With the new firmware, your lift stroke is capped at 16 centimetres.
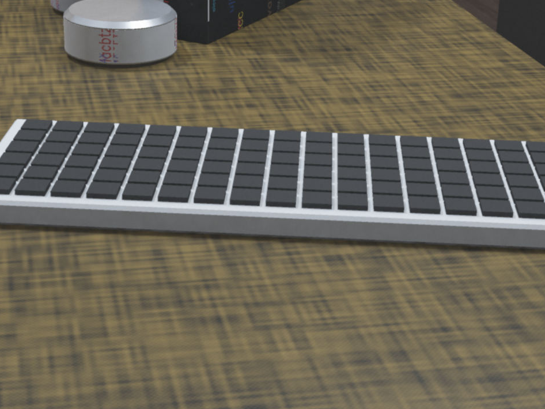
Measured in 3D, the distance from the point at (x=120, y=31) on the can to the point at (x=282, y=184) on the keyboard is 28.1 centimetres.
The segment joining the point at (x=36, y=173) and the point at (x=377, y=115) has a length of 25.9 centimetres.
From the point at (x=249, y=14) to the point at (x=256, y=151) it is 33.8 centimetres.
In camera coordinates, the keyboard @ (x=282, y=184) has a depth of 67.8 centimetres.
